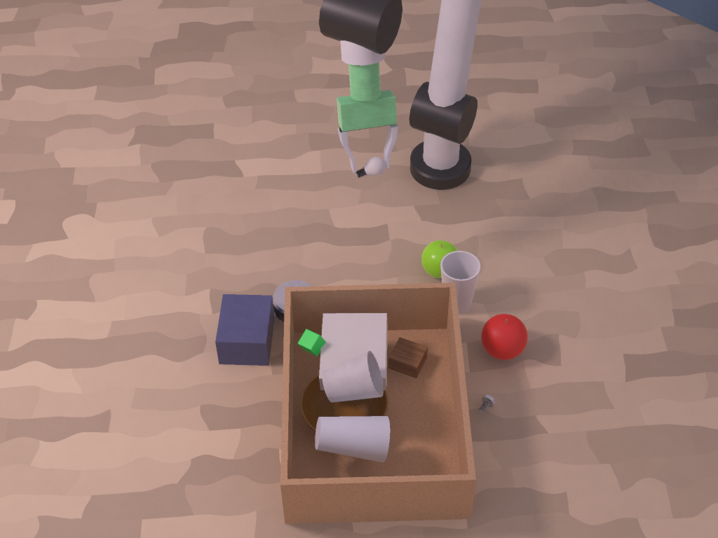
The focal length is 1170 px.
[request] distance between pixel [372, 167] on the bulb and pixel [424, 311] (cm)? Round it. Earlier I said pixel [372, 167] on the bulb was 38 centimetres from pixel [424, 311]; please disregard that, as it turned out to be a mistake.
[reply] 28
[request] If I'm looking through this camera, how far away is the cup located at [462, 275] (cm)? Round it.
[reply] 216
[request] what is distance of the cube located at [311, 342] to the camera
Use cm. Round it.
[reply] 199
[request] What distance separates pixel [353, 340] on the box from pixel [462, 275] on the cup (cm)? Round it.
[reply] 27
